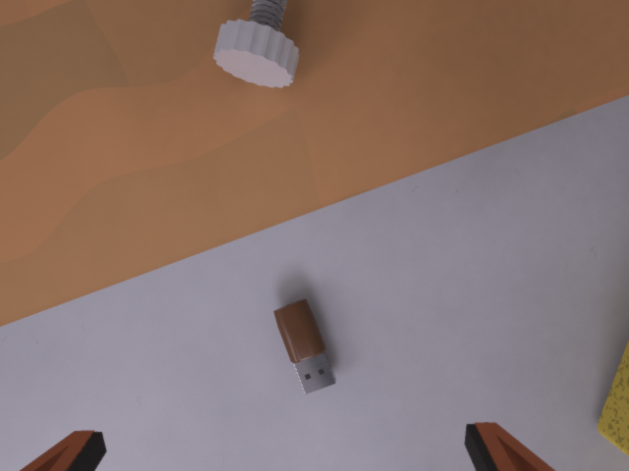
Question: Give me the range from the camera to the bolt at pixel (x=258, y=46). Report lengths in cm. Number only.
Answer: 12.8

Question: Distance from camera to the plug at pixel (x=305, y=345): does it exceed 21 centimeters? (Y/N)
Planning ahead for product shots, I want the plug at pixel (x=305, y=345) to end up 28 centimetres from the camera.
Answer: N

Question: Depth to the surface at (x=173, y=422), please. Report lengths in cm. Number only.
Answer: 15.6

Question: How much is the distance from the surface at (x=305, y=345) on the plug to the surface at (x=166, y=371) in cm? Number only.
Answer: 6

